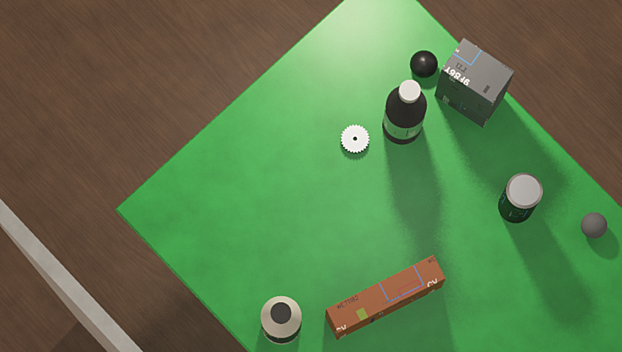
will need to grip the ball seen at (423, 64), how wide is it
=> around 0.04 m
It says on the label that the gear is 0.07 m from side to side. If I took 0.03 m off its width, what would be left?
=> 0.04 m
